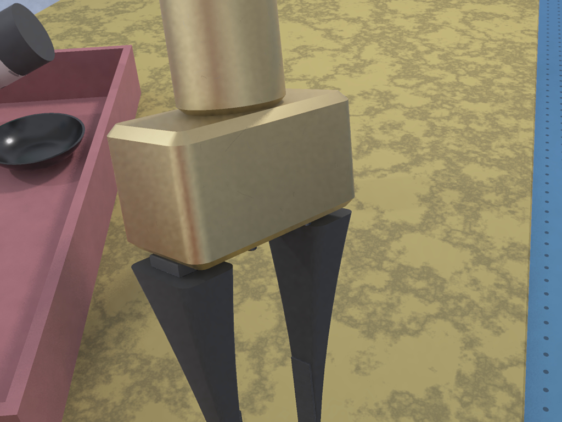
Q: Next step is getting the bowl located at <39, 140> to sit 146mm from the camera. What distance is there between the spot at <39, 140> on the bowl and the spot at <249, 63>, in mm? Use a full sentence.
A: The spot at <39, 140> on the bowl and the spot at <249, 63> are 633mm apart.
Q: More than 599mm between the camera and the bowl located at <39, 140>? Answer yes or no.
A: Yes
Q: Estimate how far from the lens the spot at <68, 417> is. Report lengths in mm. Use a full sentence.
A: In camera coordinates, the spot at <68, 417> has a depth of 478mm.
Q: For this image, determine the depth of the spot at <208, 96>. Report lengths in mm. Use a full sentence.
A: The spot at <208, 96> is at a depth of 246mm.
